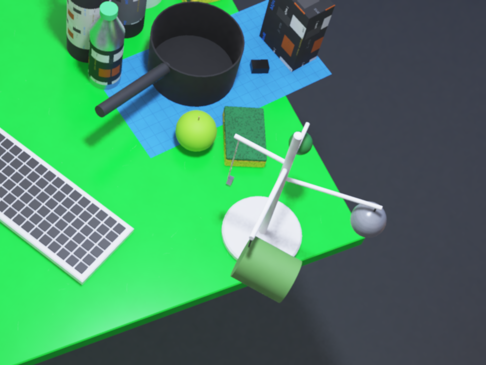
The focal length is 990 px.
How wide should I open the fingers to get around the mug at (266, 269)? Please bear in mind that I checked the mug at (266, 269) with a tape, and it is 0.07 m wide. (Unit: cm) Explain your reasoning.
True size ≈ 7.0 cm (your figure)
No estimate is needed, so the answer is 7.0 cm.
